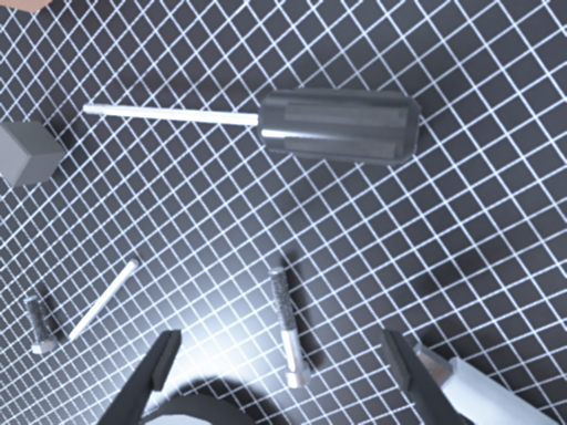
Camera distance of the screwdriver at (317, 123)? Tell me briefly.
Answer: Looks like 11.6 cm.
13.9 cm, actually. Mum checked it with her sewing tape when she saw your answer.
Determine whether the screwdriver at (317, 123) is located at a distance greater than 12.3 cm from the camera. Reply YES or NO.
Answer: YES
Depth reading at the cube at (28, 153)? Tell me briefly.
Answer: The depth is 18.9 cm.
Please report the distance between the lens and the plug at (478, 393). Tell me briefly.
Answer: 15 cm.
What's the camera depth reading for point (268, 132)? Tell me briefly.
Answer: 14.6 cm from the camera.
